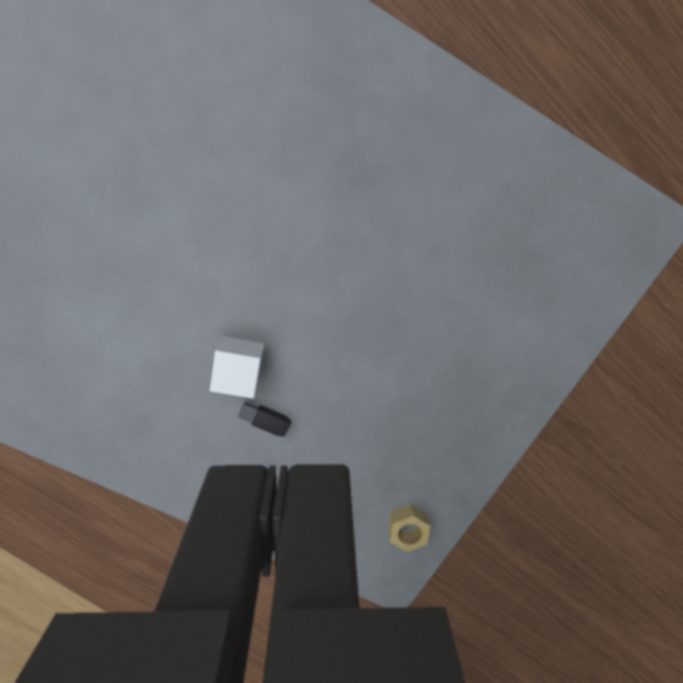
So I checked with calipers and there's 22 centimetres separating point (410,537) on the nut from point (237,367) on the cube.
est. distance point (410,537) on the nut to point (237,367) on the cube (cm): 22
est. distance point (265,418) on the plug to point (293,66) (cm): 25.6
